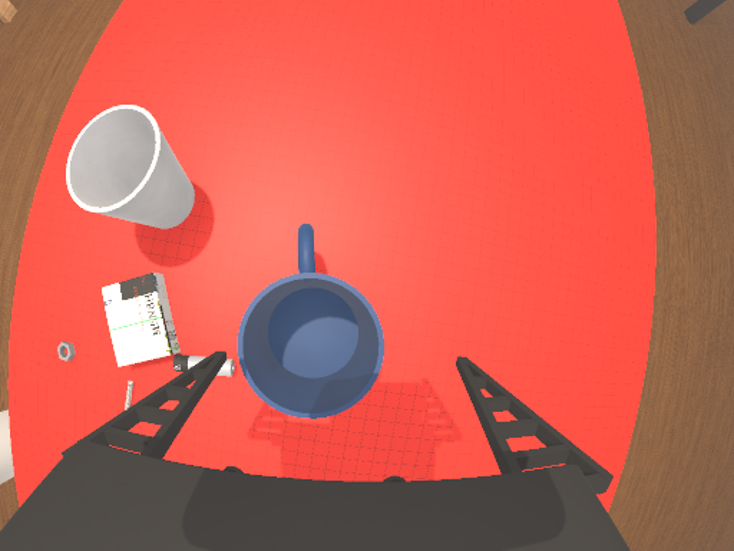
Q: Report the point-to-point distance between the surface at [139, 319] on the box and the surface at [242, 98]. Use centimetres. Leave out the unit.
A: 22
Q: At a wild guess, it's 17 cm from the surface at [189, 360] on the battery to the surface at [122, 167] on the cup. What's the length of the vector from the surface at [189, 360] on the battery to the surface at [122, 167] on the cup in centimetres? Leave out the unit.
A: 16
